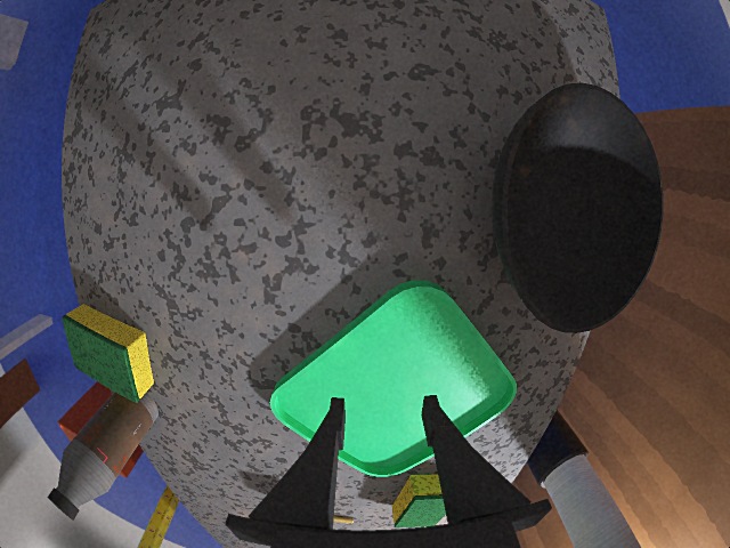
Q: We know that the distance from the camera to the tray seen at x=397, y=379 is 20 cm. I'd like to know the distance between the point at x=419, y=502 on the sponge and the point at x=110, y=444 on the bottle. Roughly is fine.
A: 29 cm.
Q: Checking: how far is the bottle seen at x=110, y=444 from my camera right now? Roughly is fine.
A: 14 cm.
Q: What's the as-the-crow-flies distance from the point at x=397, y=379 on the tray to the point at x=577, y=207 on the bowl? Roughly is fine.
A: 19 cm.
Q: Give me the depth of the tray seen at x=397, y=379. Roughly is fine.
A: 20 cm.
